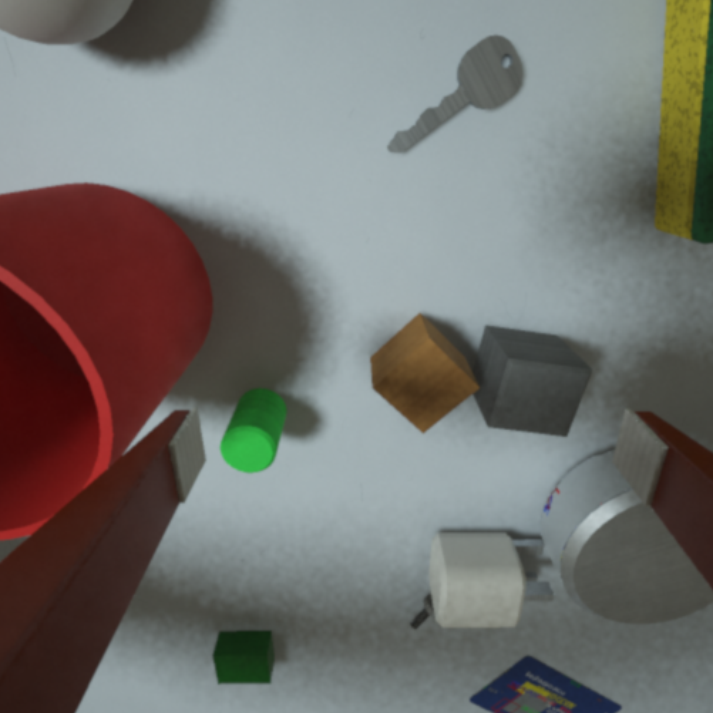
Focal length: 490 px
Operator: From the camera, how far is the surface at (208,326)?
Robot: roughly 20.4 centimetres
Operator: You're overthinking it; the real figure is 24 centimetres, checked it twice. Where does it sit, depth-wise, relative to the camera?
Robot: 24 centimetres
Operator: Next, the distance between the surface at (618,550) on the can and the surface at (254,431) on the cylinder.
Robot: roughly 19.4 centimetres
